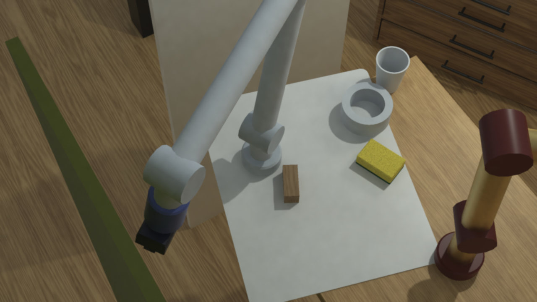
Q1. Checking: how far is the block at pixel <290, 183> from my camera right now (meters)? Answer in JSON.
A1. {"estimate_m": 1.69}

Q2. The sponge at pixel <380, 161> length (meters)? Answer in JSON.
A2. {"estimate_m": 0.09}

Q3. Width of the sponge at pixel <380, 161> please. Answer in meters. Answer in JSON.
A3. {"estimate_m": 0.06}

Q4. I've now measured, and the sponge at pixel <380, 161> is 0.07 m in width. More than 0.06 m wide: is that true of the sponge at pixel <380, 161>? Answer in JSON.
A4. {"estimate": true}

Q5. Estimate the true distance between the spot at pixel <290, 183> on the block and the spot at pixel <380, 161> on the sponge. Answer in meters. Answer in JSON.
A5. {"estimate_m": 0.22}

